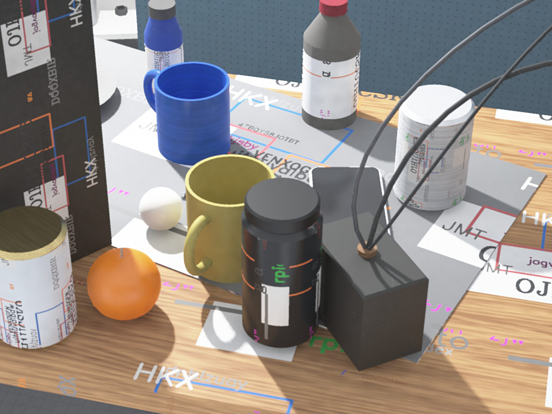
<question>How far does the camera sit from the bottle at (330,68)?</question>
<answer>1346 millimeters</answer>
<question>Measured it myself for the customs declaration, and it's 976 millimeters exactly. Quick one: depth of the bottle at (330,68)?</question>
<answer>976 millimeters</answer>
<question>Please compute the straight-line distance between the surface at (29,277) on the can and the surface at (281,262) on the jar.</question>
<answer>155 millimeters</answer>
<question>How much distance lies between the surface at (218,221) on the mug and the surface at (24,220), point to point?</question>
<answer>127 millimeters</answer>
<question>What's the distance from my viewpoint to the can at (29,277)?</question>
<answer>765 millimeters</answer>
